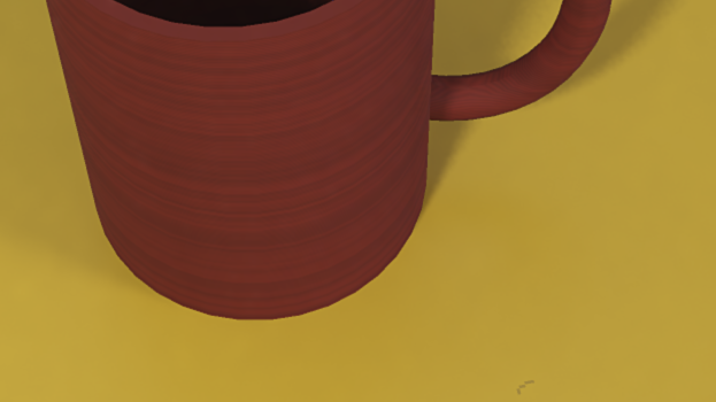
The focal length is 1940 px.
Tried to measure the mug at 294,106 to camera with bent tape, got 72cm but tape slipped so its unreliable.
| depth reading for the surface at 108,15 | 34cm. |
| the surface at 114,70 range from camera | 36cm. |
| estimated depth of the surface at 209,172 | 37cm. |
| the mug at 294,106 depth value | 36cm. |
